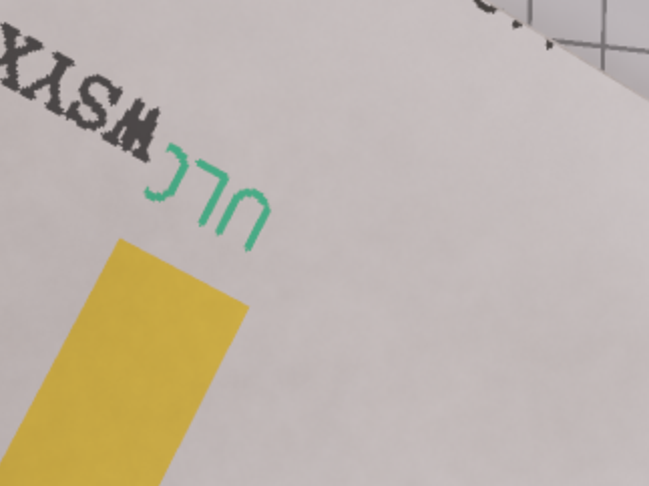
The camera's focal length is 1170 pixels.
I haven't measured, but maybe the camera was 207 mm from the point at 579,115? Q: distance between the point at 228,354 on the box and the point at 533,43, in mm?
~60 mm.
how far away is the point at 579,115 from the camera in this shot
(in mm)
~164 mm.
